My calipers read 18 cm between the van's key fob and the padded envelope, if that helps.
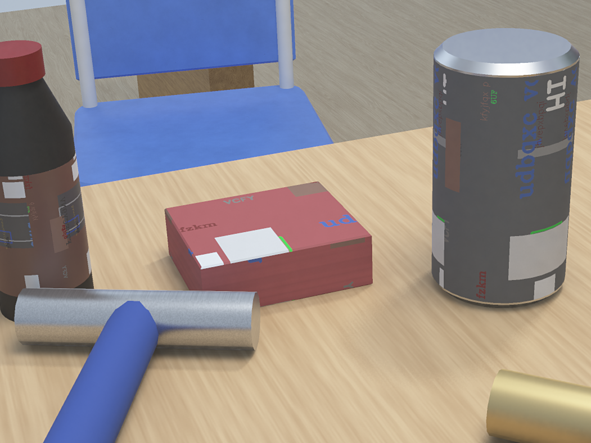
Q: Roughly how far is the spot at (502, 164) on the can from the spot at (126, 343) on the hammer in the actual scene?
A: 18.5 cm
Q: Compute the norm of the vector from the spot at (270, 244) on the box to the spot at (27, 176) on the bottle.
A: 12.1 cm
